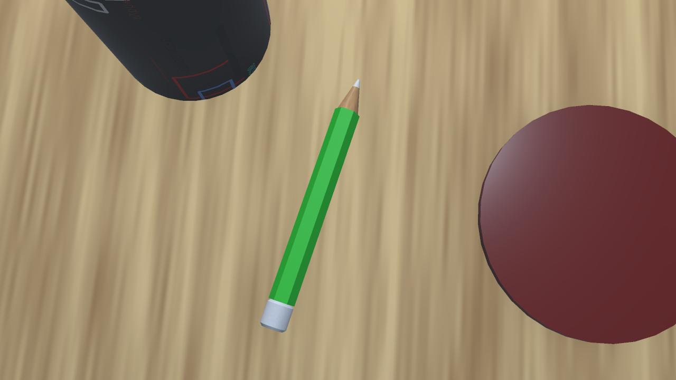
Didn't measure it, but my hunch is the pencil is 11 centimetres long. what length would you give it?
Around 10 centimetres.
